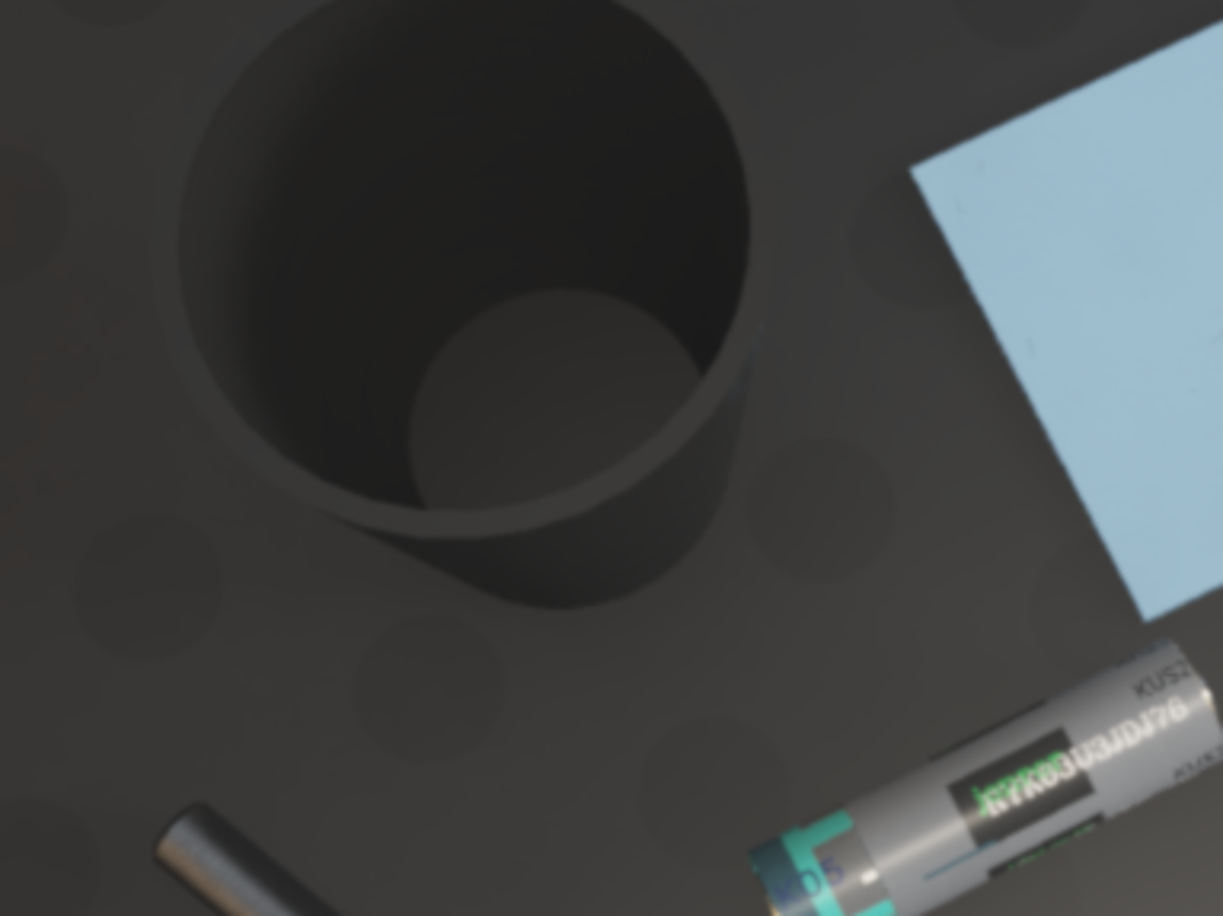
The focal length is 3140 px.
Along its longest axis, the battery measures 65 mm.
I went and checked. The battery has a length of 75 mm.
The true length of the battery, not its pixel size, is 75 mm.
